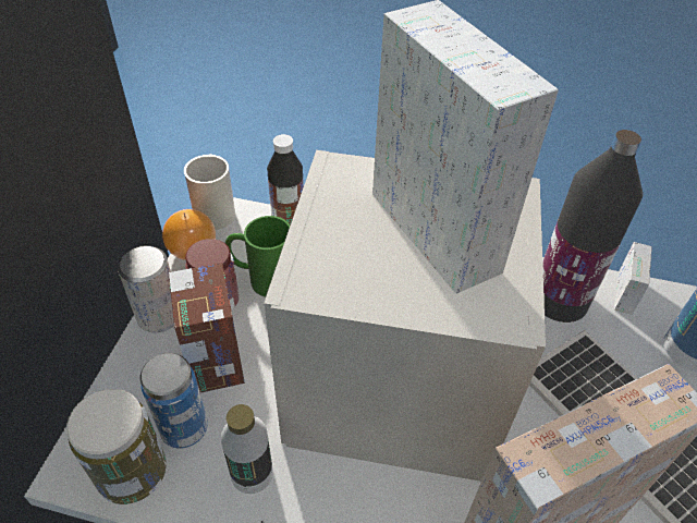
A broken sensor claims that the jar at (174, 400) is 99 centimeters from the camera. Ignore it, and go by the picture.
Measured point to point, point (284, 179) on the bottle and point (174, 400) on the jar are 39.7 centimeters apart.
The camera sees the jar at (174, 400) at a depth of 73.7 centimeters.
